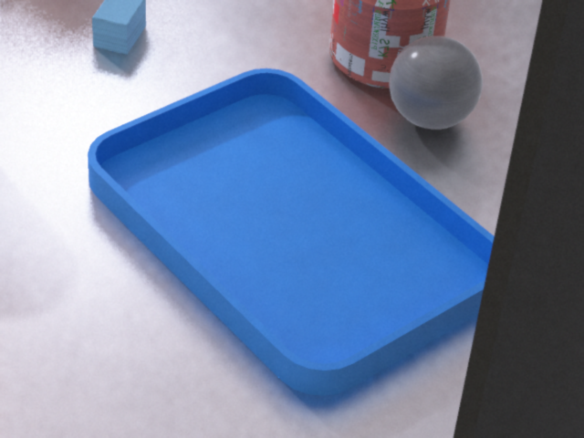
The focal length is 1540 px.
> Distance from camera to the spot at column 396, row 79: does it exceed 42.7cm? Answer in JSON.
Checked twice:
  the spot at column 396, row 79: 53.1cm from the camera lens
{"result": true}
